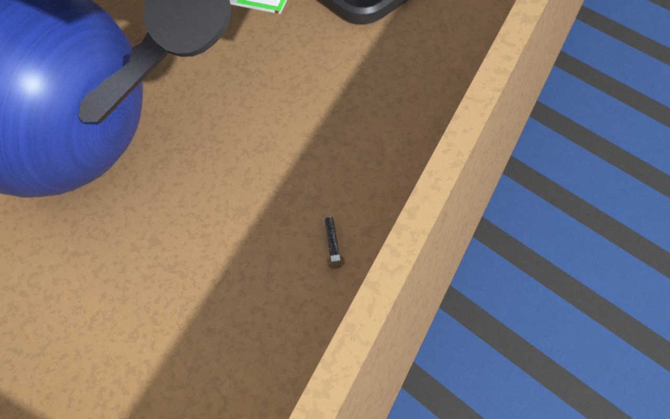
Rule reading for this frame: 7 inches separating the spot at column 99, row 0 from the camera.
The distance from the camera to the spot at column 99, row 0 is 7 inches.
